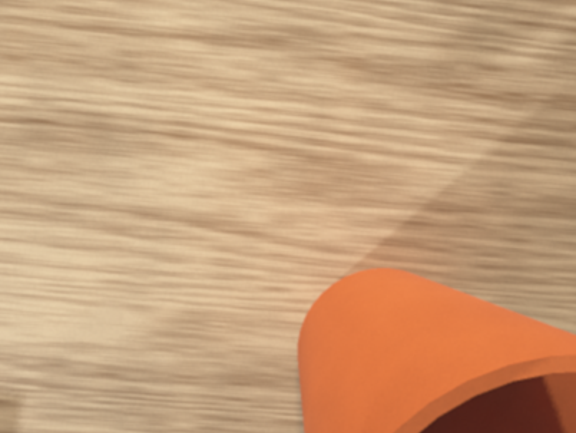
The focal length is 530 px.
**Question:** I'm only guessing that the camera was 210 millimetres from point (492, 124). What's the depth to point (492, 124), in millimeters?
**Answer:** About 187 millimetres.

